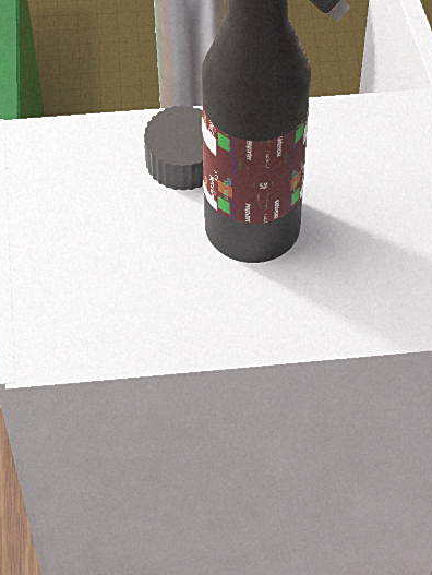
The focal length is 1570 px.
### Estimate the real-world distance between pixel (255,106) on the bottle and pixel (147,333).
Around 164 mm, point to point.

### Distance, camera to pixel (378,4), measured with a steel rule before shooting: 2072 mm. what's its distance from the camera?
That's given as 2072 mm.

